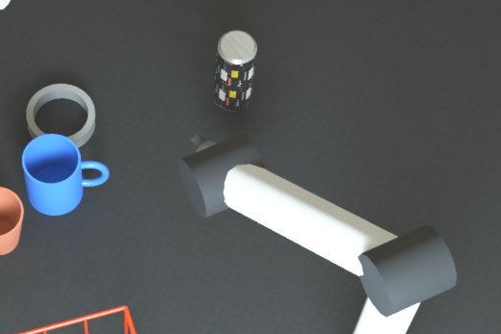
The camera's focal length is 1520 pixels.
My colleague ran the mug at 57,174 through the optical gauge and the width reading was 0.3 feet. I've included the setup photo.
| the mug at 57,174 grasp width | 0.3 feet |
